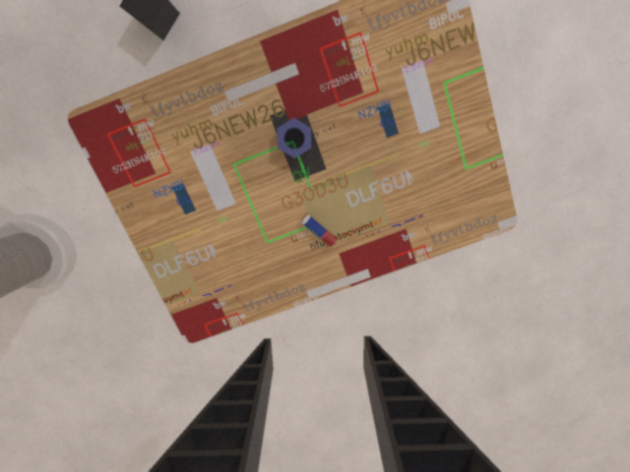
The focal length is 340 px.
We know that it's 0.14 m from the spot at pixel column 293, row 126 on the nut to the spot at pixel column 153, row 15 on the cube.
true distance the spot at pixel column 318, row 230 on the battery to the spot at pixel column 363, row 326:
0.126 m
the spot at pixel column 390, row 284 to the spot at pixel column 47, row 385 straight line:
0.402 m
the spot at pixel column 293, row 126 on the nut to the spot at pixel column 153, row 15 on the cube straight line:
0.14 m
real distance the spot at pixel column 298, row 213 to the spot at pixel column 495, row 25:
0.25 m
